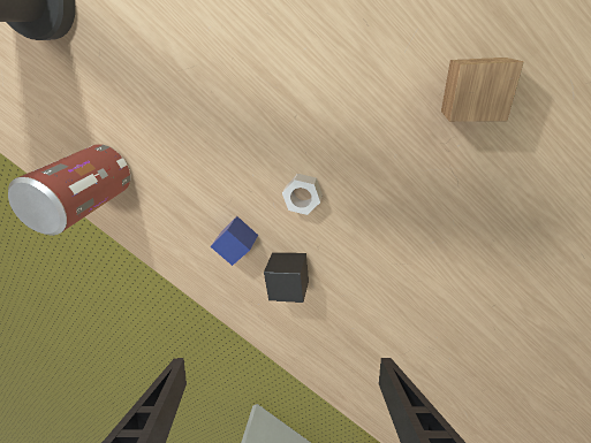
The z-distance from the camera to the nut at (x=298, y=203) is 40.3 cm.
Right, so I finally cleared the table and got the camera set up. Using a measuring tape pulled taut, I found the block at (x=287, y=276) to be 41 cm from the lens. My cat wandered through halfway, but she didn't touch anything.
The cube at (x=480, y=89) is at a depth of 28.8 cm.
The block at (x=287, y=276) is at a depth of 41 cm.
